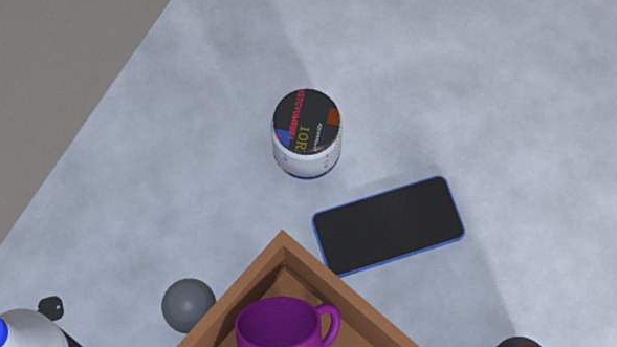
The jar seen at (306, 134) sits 119.1 centimetres from the camera.
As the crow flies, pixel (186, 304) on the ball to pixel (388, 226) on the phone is 23.2 centimetres.
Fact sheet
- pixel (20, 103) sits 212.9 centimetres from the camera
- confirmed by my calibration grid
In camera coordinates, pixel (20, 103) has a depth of 212.9 centimetres.
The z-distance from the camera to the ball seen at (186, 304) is 118.3 centimetres.
